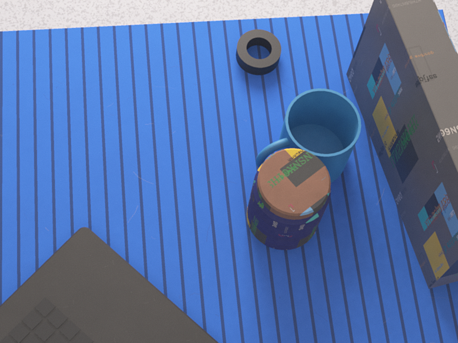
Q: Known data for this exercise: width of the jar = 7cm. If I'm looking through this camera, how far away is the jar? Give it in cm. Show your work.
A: Physical span = 7.0 cm (your figure)
Edges: (253, 183), (322, 214)
Apparent span = sqrt((322 - 253)^2 + (214 - 183)^2) = 76 px
Focal length ≈ 870 px
Distance from the camera = focal length * physical span / apparent span = 870 * 7.0 / 76 = 80.1 cm
